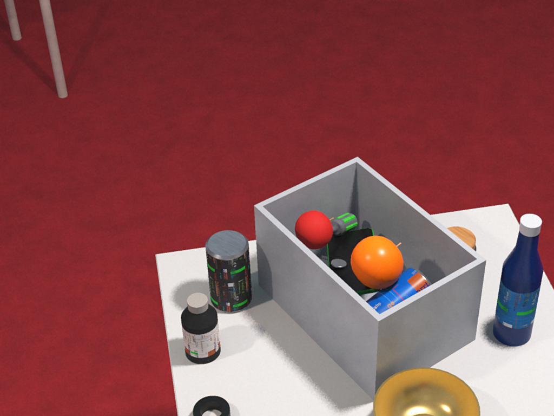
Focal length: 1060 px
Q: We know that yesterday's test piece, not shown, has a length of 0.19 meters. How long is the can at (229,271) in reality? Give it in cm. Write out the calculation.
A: Depth ≈ 165.0 cm
Opposite edges: (226, 230), (231, 312)
Size in the image = √((231 - 226)² + (312 - 230)²) = 82 px
Physical size = depth · size in the image / focal length = 165.0 · 82 / 1060 = 12.8 cm
